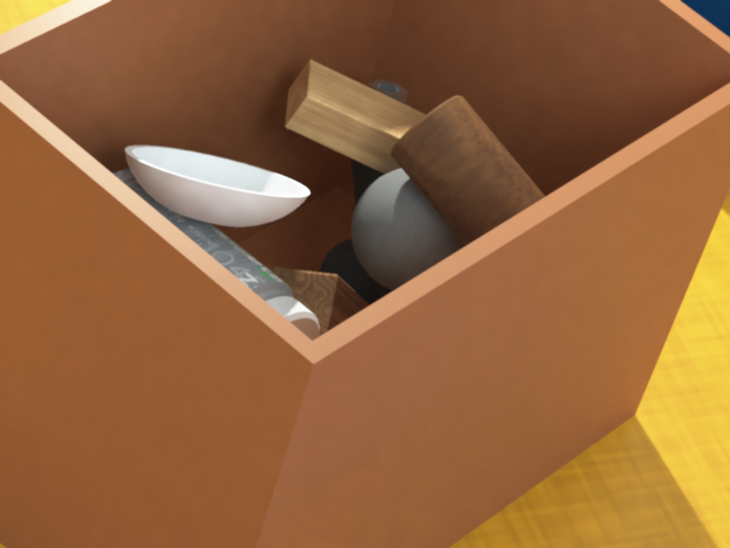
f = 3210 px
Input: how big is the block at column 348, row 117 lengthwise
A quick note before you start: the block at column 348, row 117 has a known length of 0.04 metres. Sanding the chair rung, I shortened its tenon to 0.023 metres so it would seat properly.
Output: 0.04 metres
